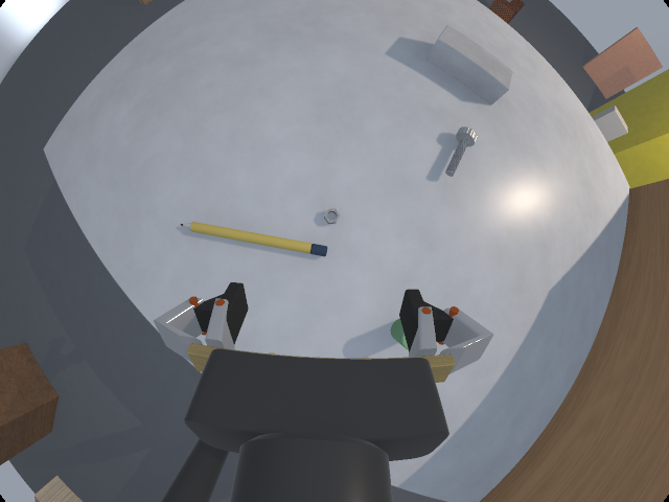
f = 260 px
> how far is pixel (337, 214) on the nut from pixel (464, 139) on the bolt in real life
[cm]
17.1
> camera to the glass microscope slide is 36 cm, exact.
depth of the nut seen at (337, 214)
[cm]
23.5
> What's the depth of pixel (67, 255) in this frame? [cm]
73
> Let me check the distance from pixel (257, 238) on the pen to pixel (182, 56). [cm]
28.7
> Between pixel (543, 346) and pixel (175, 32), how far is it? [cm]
70.9
